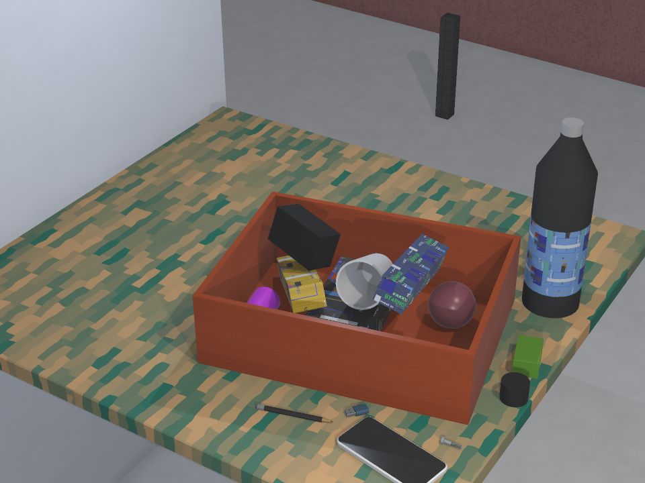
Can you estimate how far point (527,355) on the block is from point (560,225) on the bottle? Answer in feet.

About 0.6 feet

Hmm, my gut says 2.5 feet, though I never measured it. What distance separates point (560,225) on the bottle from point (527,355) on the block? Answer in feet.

About 0.6 feet

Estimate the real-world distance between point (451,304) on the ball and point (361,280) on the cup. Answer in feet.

About 0.5 feet

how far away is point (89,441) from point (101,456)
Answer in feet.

About 0.2 feet

